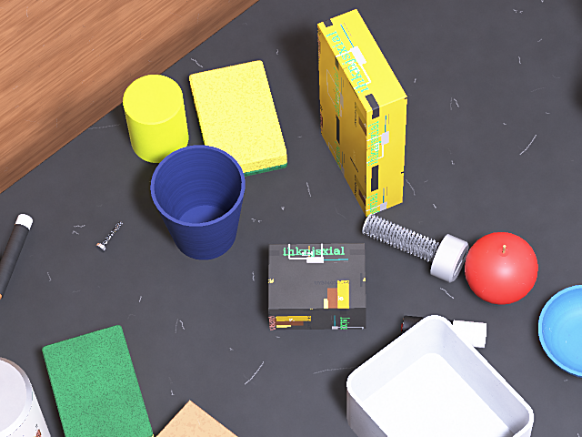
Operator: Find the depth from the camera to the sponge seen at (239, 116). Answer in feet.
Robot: 5.3 feet
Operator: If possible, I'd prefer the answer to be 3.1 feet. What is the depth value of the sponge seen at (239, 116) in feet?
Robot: 5.3 feet
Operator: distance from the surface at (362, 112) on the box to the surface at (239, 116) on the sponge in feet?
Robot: 0.6 feet
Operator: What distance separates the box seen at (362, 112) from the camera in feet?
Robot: 4.8 feet
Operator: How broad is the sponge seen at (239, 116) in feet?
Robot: 0.2 feet
